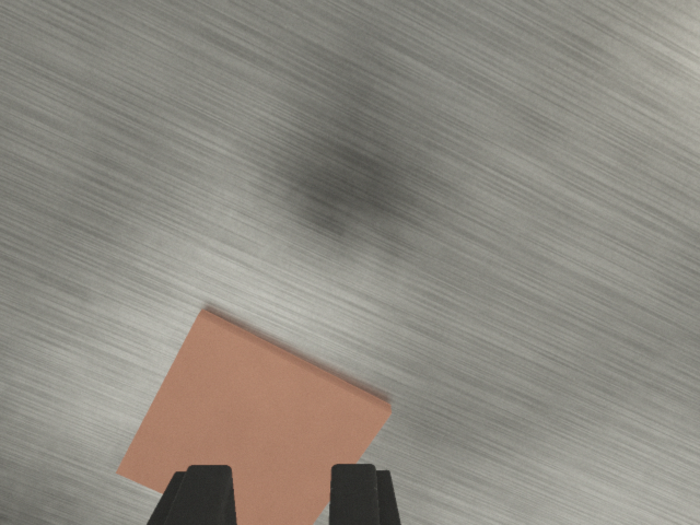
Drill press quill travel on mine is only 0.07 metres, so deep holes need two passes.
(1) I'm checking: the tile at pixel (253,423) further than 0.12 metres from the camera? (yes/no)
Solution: Yes
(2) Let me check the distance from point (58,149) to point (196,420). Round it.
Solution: 0.08 metres
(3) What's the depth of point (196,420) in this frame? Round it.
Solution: 0.15 metres
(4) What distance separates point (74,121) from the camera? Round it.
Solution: 0.13 metres
